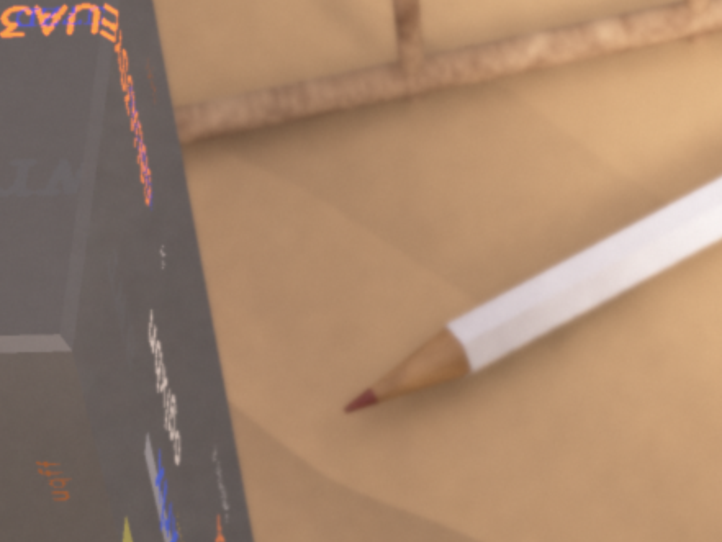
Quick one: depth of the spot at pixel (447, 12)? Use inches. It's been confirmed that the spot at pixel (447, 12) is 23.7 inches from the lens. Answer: 23.7 inches
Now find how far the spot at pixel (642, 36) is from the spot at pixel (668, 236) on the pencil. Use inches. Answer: 2.2 inches
